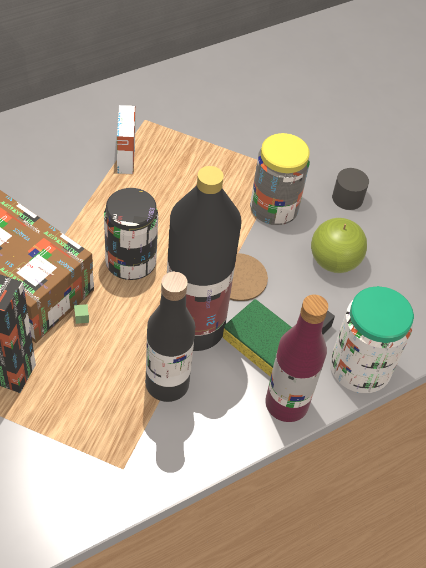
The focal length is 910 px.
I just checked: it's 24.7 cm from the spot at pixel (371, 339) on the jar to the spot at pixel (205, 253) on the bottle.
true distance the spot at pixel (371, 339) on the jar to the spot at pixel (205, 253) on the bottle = 24.7 cm
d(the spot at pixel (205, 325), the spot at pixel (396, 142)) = 56.1 cm
